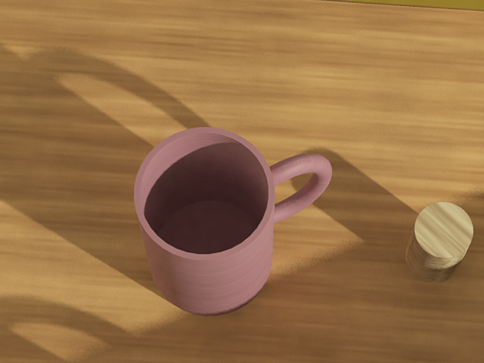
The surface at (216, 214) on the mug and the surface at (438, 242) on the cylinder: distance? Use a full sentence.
Between the surface at (216, 214) on the mug and the surface at (438, 242) on the cylinder, the distance is 12.9 cm.

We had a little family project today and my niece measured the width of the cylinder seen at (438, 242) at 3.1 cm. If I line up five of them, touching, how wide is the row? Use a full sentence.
It works out to 15.5 cm.

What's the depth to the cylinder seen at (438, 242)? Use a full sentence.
The z-distance from the camera to the cylinder seen at (438, 242) is 80 cm.

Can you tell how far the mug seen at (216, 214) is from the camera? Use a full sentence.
Along the camera's viewing axis, the mug seen at (216, 214) is 85.4 cm out.

